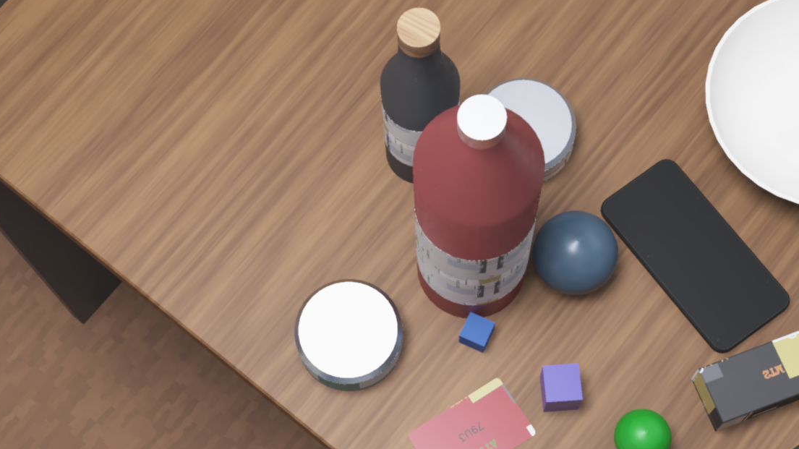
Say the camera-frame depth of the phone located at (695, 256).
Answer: 121.3 centimeters
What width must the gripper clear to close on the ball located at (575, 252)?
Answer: 6.5 centimeters
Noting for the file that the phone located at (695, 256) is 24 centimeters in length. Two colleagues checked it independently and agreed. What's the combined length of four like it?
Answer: 96 centimeters
